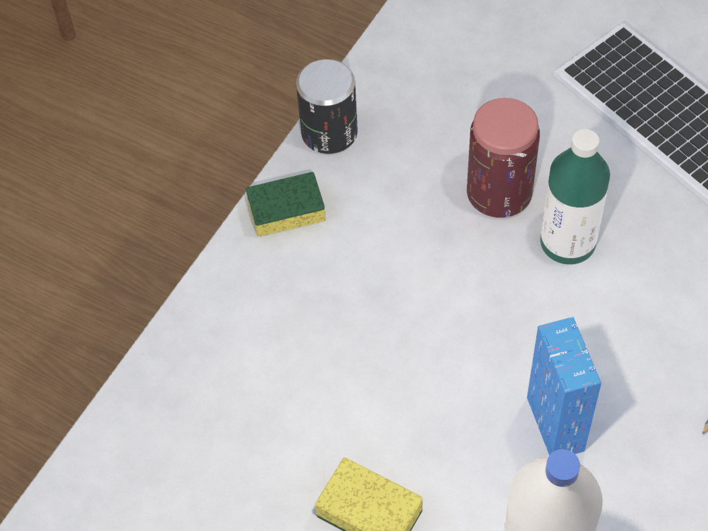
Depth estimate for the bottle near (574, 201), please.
around 1.64 m
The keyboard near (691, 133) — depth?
around 1.84 m
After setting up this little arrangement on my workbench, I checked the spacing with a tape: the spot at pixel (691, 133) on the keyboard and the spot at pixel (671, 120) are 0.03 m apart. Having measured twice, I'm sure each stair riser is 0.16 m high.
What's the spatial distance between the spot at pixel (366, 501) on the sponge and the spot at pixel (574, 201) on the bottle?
around 0.38 m
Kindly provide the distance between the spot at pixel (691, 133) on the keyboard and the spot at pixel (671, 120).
0.03 m
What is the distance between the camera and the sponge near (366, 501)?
around 1.43 m
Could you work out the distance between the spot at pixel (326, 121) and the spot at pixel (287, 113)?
around 0.88 m
